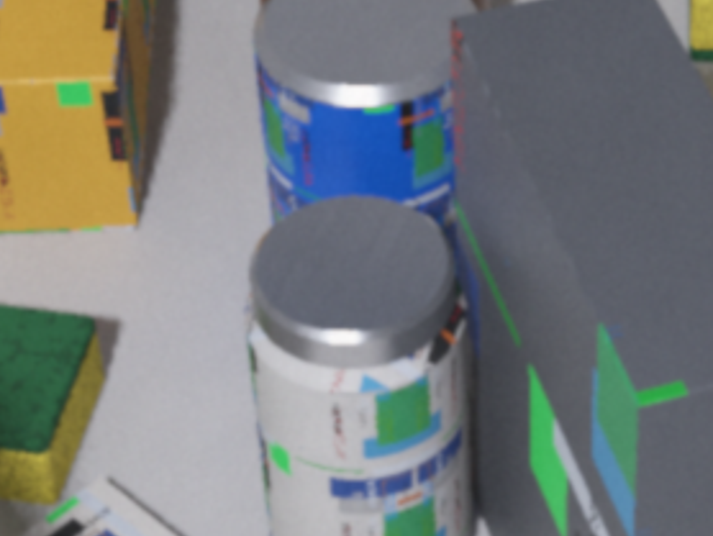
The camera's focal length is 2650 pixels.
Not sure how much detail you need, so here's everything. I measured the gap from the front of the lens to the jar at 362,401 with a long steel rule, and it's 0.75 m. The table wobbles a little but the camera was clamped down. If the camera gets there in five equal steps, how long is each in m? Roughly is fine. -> That comes to 0.15 m.
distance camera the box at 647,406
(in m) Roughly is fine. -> The depth is 0.62 m.
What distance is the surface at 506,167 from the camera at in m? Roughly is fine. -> Depth: 0.7 m.
